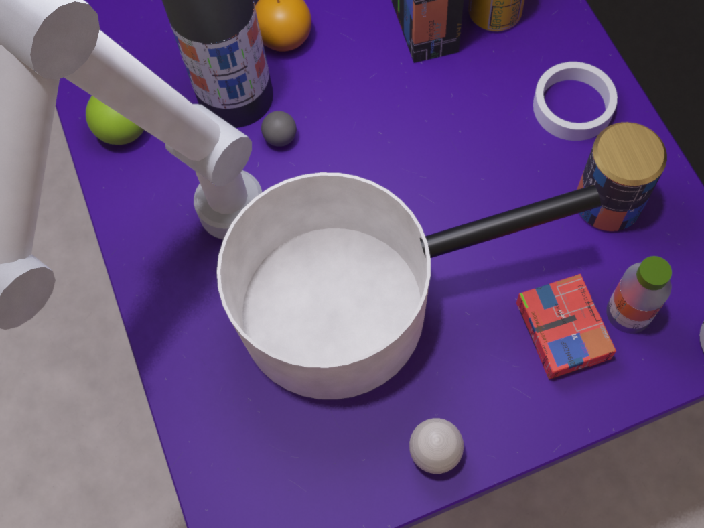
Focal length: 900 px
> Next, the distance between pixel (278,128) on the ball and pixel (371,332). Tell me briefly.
~252 mm
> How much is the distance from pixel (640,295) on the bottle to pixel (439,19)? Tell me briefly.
It's about 389 mm.
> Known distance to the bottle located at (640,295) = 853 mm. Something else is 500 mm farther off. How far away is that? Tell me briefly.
That would be 1353 mm.
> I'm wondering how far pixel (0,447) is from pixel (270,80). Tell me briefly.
Straight line: 857 mm.
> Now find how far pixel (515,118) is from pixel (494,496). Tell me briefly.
Straight line: 687 mm.
